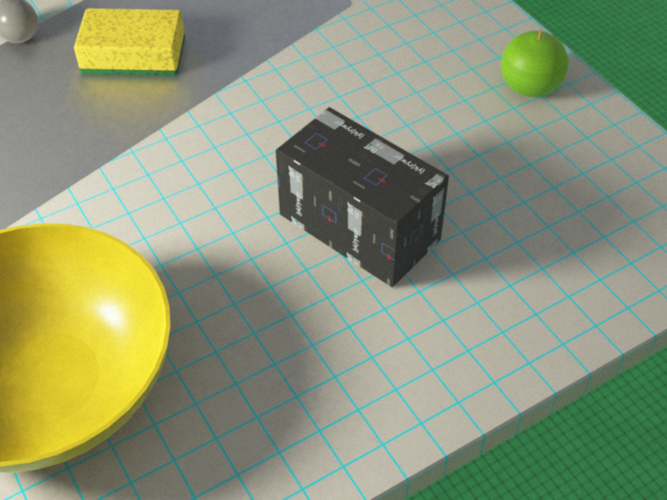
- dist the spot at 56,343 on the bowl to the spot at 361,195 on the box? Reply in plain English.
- approx 253mm
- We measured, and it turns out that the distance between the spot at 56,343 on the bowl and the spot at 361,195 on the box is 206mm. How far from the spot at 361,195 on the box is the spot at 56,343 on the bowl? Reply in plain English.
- It comes to 206mm.
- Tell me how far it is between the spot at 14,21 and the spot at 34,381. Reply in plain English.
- 317mm
